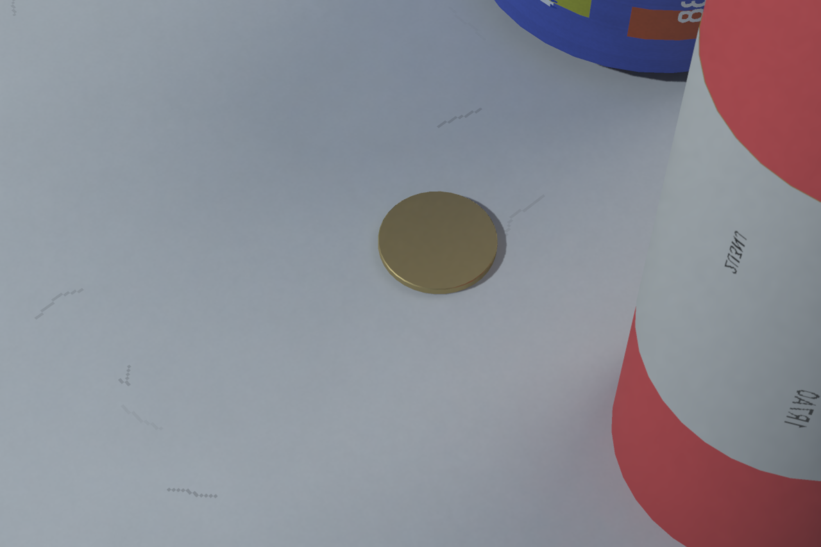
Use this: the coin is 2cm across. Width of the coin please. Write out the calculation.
Actual size: about 2.0 cm, as given
So the width is 2.0 cm.
